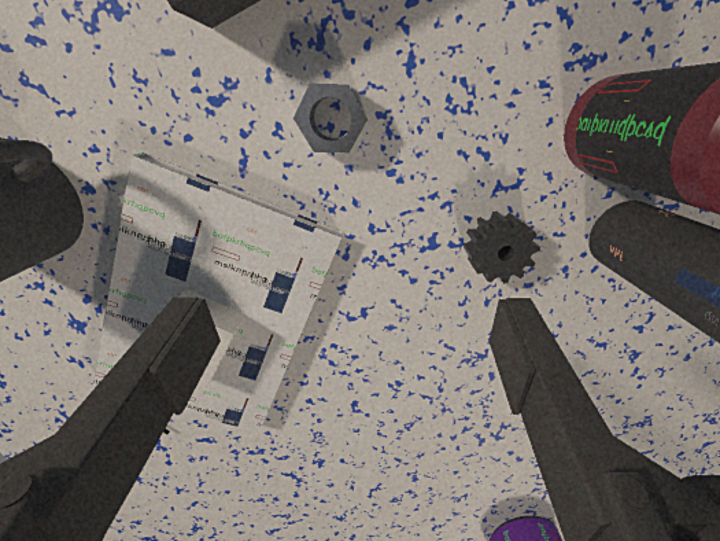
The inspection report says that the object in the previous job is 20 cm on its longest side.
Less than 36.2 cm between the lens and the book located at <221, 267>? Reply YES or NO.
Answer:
YES
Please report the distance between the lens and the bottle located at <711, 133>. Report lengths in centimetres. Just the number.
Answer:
12.1
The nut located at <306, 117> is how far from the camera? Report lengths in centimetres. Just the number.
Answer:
20.5
